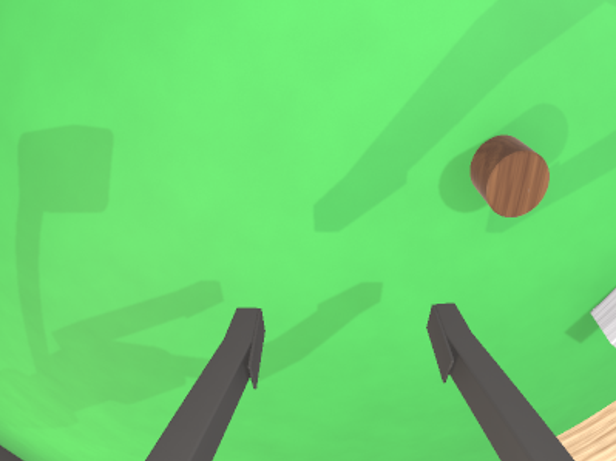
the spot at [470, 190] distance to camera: 15.1 cm.
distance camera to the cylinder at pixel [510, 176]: 12.3 cm.
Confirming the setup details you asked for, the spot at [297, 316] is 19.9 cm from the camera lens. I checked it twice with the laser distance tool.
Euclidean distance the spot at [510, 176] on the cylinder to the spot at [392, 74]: 6.2 cm.
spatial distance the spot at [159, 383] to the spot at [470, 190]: 26.6 cm.
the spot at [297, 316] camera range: 19.9 cm.
